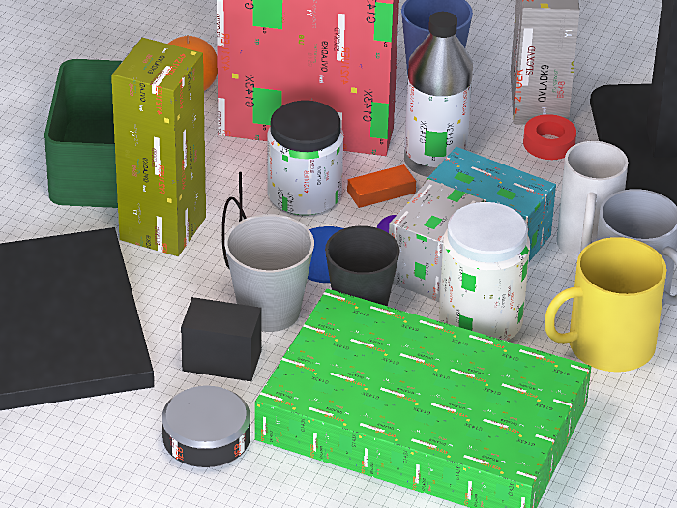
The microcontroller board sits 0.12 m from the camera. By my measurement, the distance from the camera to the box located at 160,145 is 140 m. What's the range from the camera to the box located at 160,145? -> It looks closer to 2.5 m, so I'd double-check that 140 m.
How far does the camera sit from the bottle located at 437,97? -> 2.6 m
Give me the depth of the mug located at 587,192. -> 2.5 m
